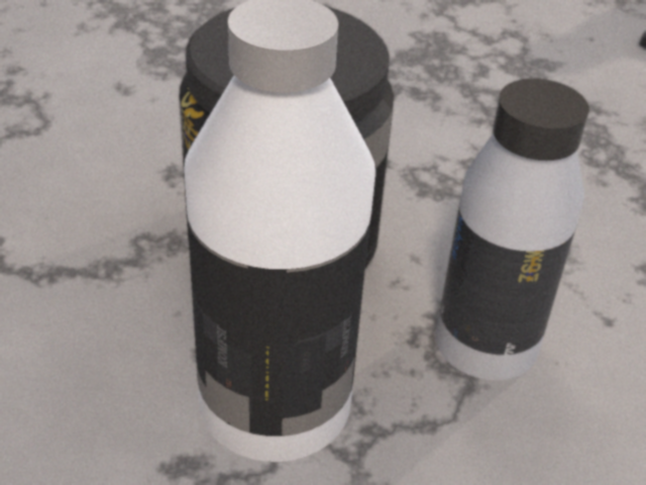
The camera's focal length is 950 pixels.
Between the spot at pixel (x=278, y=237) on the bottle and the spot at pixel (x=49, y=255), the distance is 18.3 centimeters.
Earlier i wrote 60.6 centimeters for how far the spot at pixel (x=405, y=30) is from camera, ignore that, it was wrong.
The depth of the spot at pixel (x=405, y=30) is 58.5 centimeters.
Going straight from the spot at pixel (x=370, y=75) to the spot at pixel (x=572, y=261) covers 14.3 centimeters.
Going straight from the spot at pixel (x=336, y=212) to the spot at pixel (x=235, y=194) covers 3 centimeters.
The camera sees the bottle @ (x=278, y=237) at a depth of 27.3 centimeters.
